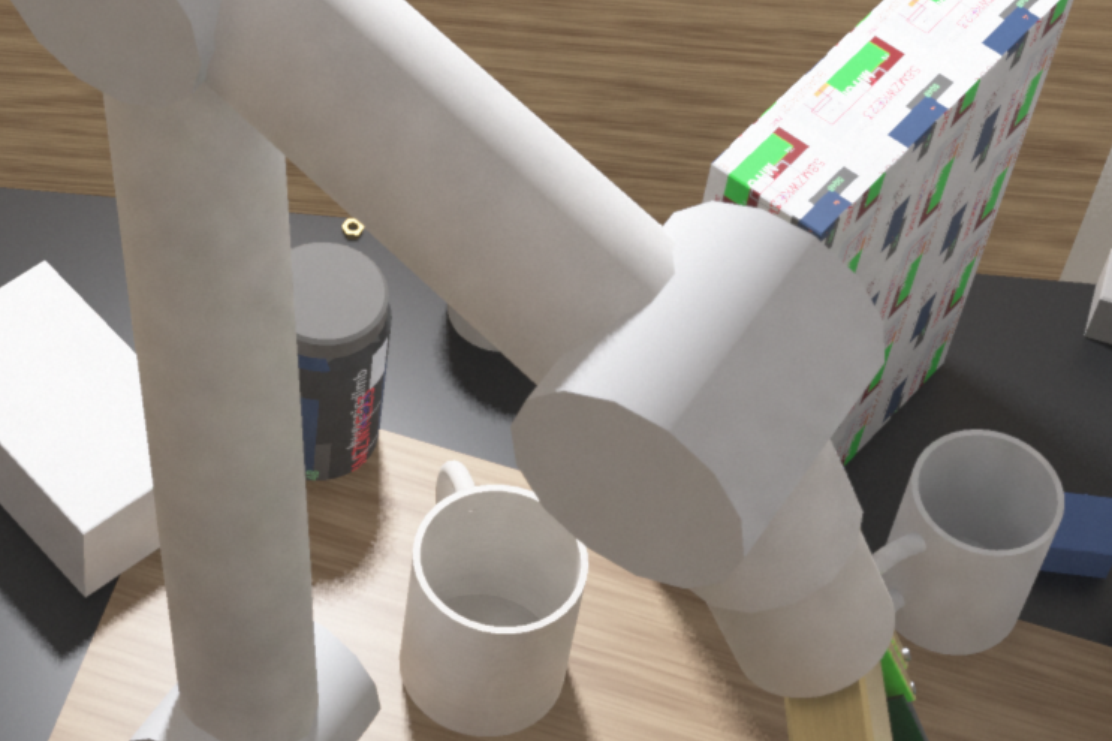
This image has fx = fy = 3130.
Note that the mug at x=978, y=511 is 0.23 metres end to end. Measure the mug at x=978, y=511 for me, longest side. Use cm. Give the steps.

True size ≈ 23.0 cm (from the question)
So the length is 23.0 cm.
